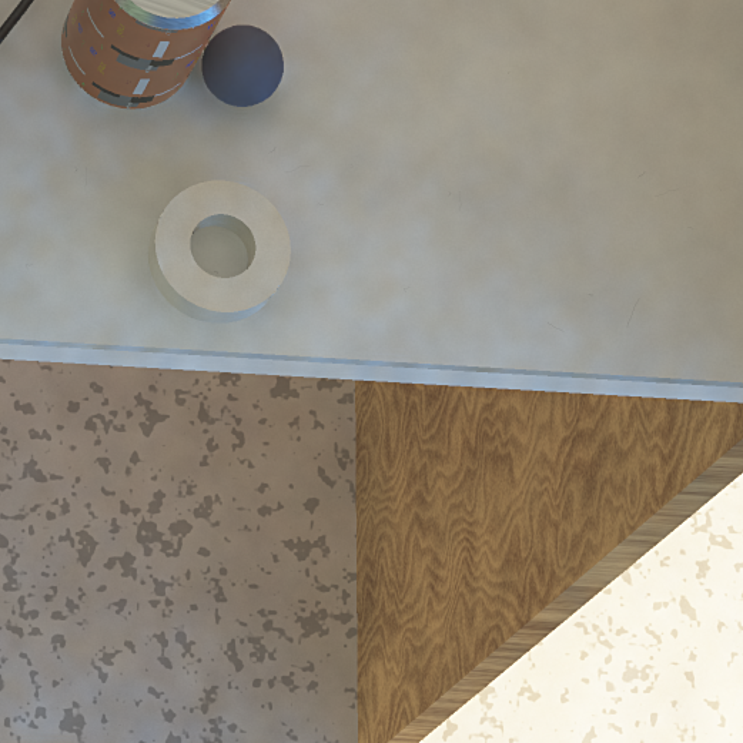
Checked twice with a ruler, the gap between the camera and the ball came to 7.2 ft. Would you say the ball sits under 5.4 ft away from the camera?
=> no
